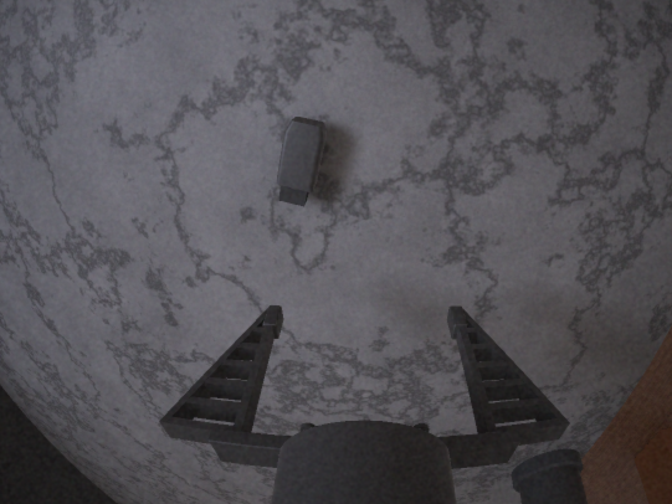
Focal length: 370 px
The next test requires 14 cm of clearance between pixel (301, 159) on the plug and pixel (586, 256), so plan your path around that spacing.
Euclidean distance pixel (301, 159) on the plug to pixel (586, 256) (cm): 19
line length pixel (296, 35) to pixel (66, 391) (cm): 53
